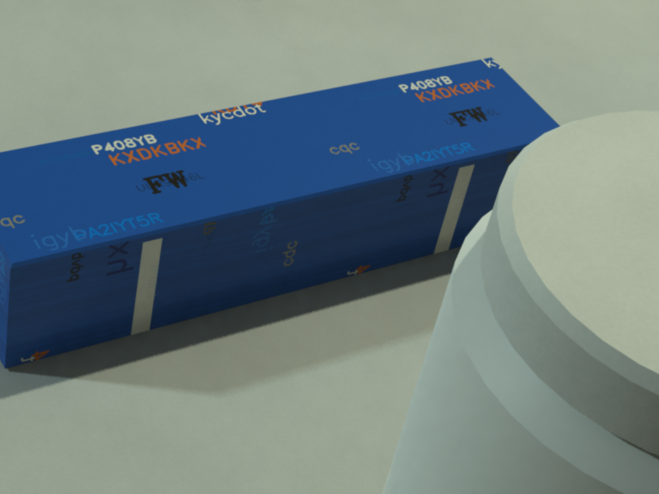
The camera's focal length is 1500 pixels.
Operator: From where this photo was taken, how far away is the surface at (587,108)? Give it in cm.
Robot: Maybe 54.2 cm.
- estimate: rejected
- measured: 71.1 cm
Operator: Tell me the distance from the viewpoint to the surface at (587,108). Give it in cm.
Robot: It's 71.1 cm away.
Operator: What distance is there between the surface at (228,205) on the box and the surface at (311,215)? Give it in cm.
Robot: 3.5 cm
